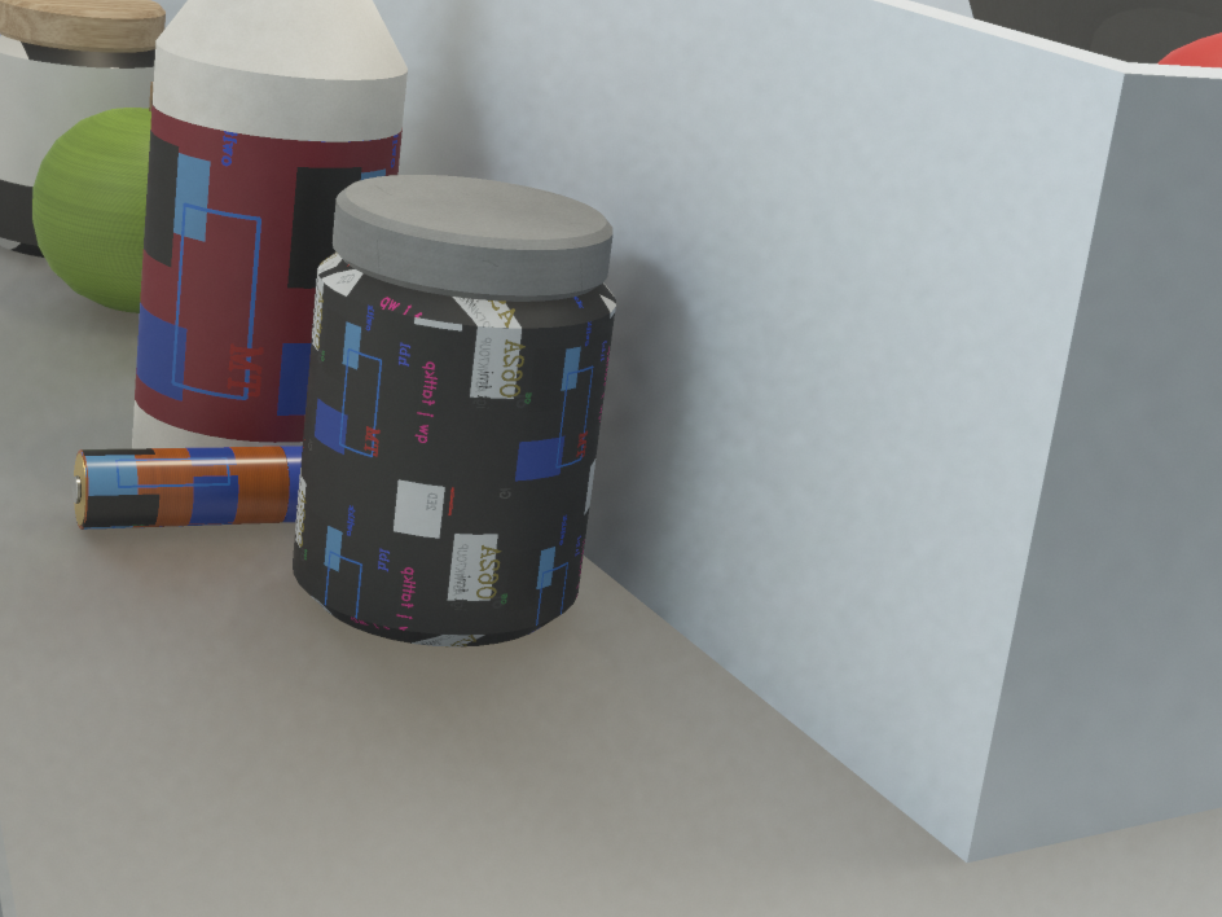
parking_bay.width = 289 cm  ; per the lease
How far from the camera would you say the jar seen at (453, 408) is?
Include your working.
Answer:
Real size ≈ 11.8 cm
Edges: (434, 645), (476, 179)
Apparent size = √((476 − 434)² + (645 − 179)²) = 468 px
Focal length ≈ 2050 px
Distance = focal length × real size ÷ apparent size = 2050 × 11.8 ÷ 468 = 51.7 cm
